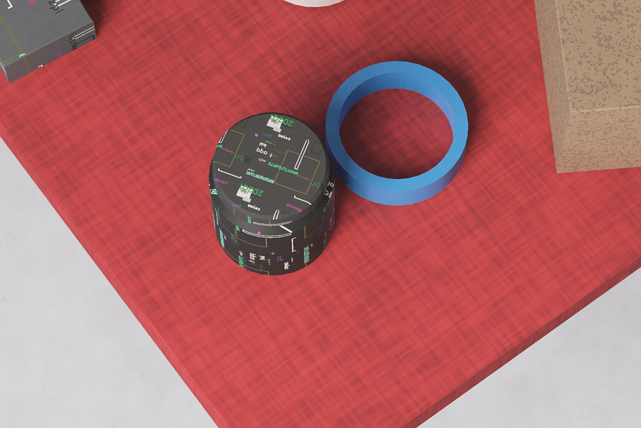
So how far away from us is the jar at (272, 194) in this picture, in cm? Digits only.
145
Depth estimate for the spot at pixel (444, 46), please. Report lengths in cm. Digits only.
159
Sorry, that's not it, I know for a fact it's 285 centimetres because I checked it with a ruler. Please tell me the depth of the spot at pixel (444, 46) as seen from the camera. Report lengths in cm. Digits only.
285
